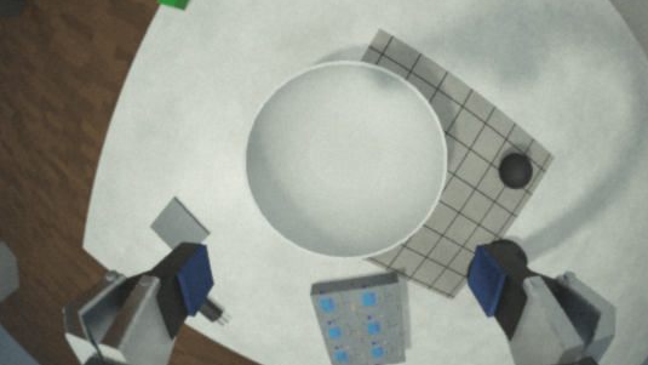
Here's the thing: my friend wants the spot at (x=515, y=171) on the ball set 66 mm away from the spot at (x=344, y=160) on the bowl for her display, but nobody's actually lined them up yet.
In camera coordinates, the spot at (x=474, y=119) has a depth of 313 mm.
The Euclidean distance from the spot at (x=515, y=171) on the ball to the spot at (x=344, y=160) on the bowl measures 192 mm.
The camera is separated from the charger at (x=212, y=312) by 402 mm.
